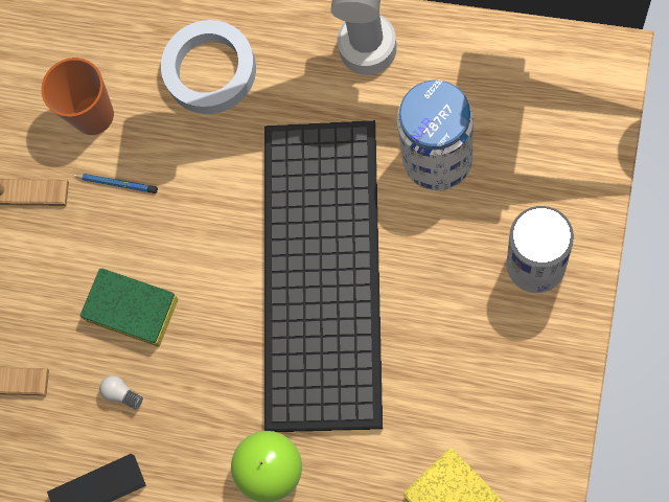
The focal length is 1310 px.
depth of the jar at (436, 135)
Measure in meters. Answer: Roughly 1.37 m.
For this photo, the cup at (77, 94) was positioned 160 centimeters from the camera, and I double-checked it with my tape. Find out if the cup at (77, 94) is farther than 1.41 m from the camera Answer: Yes.
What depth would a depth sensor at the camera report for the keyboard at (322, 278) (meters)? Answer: The camera is 1.51 m from the keyboard at (322, 278).
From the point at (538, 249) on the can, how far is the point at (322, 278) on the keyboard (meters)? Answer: Straight line: 0.26 m.
